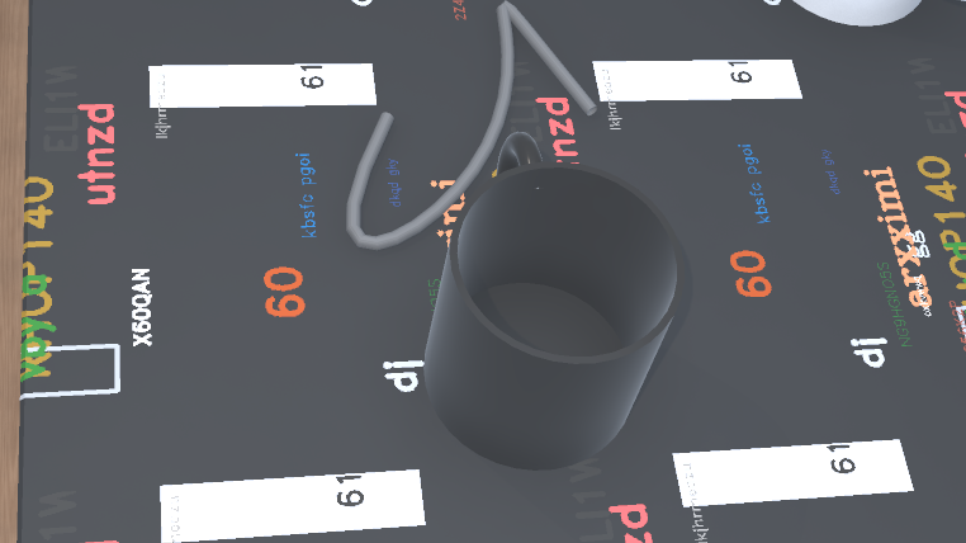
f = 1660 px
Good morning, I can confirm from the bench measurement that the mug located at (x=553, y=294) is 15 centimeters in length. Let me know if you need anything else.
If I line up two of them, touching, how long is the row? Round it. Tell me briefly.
That would be 30 centimeters.
